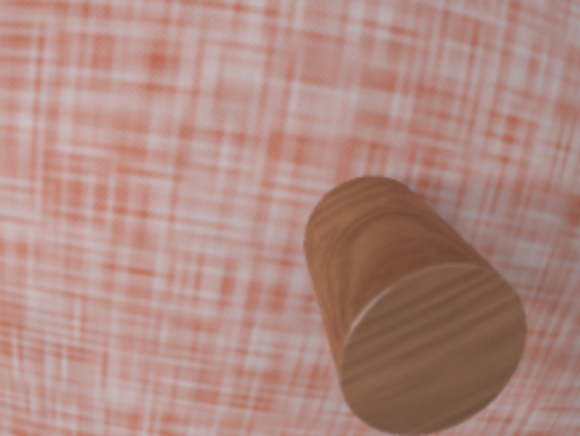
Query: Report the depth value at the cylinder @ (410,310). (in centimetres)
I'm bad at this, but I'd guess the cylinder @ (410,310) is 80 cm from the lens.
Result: 10.3 cm
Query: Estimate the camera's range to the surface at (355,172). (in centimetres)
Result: 16.6 cm
